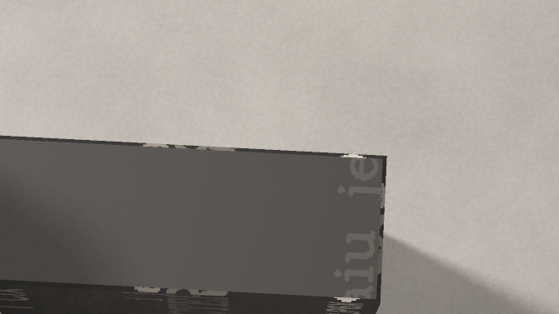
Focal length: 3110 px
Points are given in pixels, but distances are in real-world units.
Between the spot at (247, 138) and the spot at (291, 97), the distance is 13 mm.
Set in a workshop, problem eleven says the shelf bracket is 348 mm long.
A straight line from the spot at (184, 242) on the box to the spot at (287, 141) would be 102 mm long.
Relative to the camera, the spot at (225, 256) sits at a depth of 584 mm.
